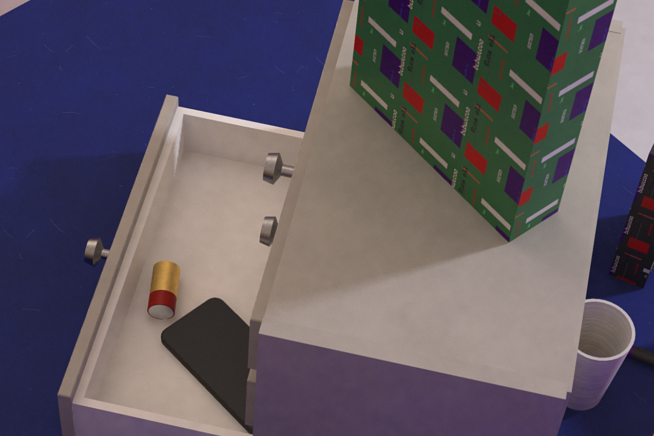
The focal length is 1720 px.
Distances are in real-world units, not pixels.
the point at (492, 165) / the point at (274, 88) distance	0.54m
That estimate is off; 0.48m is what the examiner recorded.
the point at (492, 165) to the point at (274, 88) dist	0.48m
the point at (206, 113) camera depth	1.52m
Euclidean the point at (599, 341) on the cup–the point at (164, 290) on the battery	0.36m
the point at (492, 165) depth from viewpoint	1.19m
